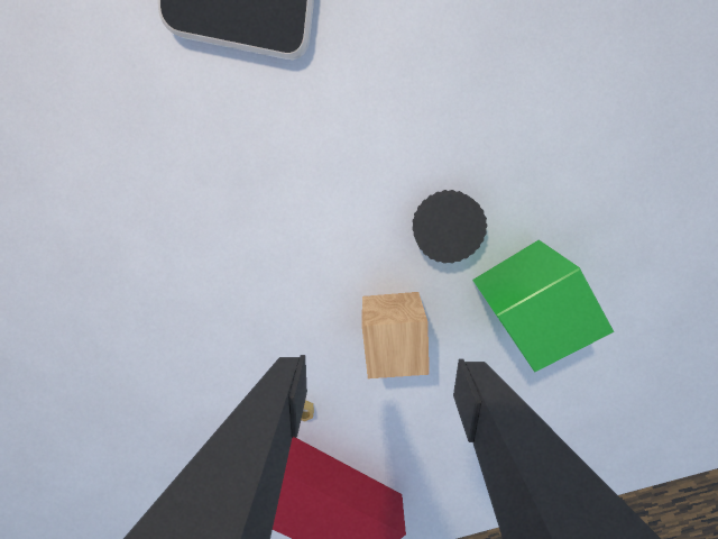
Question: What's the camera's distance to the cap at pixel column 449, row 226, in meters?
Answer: 0.192 m

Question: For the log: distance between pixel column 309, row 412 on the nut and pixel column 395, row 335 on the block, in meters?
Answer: 0.112 m

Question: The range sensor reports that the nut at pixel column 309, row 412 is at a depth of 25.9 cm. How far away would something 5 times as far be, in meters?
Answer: 1.295 m

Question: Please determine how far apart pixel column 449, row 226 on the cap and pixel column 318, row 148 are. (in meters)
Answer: 0.082 m

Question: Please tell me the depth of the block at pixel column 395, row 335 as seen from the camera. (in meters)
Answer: 0.192 m

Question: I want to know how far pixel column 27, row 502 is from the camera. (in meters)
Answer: 0.307 m

